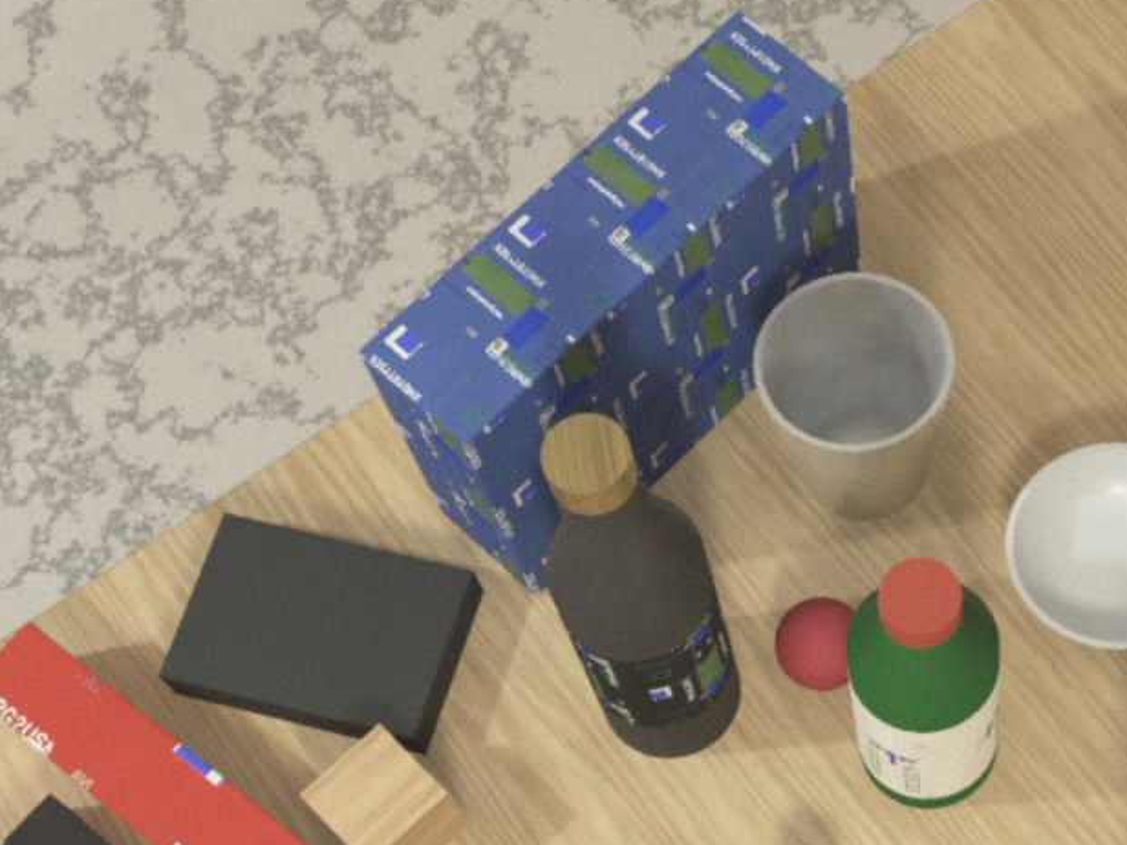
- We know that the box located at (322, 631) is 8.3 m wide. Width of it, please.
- About 8.3 centimetres, going by the photo. Is 8.3 m a typo?
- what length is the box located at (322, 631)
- Maybe 11.9 centimetres.
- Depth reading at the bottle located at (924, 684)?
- That's 84 centimetres.
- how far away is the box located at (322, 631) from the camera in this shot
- It's roughly 96.8 centimetres from the lens.
